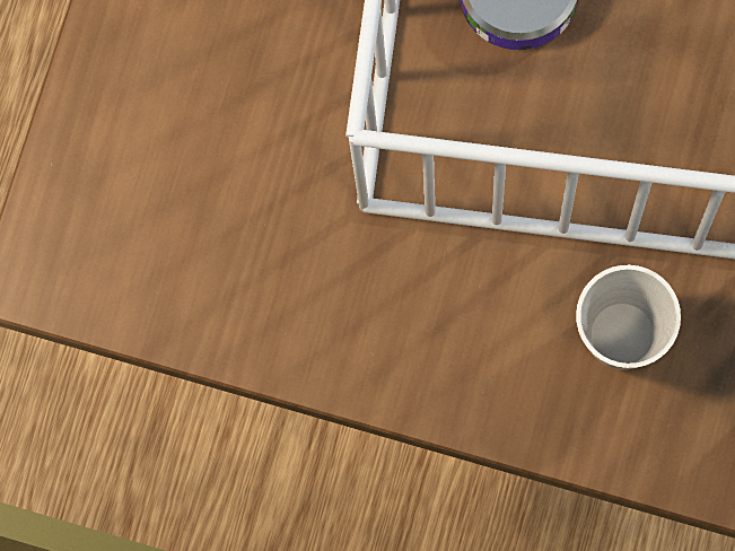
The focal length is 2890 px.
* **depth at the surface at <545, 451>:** 2 m
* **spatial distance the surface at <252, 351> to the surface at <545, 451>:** 0.2 m
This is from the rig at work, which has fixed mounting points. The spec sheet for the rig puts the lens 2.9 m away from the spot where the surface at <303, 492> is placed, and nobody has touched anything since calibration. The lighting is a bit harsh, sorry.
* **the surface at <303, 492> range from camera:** 2.9 m
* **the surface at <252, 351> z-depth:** 2 m
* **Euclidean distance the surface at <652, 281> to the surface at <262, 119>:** 0.3 m
